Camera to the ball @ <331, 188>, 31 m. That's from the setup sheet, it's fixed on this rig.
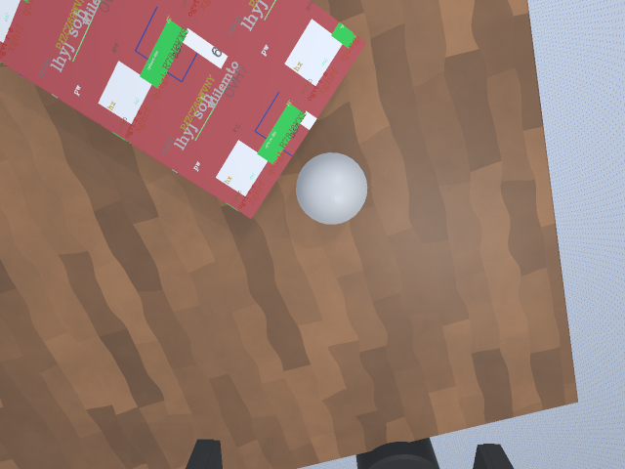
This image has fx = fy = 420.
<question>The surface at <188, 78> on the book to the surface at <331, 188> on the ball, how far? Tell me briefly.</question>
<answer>Looks like 12.8 cm.</answer>
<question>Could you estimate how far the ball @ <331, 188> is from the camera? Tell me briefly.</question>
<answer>That 31 m doesn't fit this picture. I'd estimate 30.8 cm.</answer>
